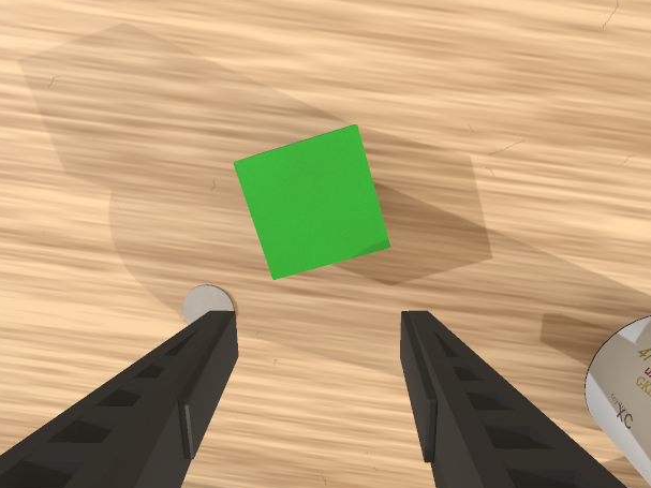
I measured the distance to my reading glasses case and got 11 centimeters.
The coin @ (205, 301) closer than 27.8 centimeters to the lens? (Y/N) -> Y.
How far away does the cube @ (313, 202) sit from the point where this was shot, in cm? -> Approximately 17.1 centimeters.
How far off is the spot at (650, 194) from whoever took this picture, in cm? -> Approximately 21.2 centimeters.
